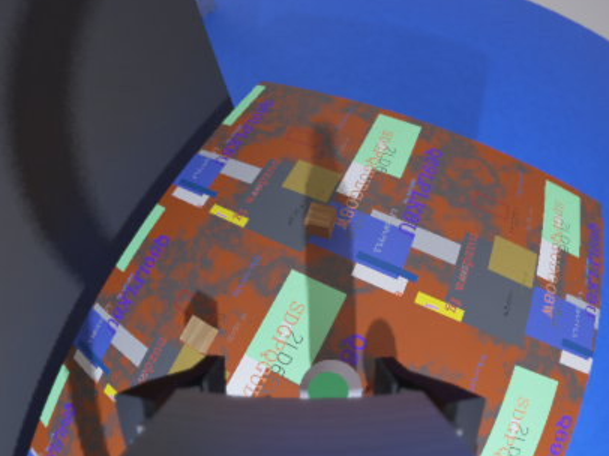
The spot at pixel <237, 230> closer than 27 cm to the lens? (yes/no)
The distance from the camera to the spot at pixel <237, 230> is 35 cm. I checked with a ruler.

No

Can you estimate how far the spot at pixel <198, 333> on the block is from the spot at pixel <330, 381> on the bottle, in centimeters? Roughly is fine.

17 cm

